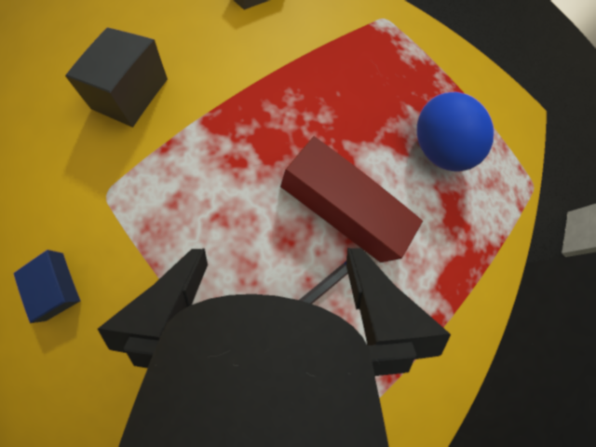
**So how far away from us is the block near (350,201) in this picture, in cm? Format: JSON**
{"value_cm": 16.2}

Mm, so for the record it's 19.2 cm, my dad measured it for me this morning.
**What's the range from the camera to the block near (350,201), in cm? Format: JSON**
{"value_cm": 19.2}

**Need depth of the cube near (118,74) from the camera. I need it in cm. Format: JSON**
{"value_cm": 16.8}

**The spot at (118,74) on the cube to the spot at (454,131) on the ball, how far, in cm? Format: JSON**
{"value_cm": 24.2}

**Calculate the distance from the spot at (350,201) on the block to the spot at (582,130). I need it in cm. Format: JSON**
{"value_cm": 328.6}

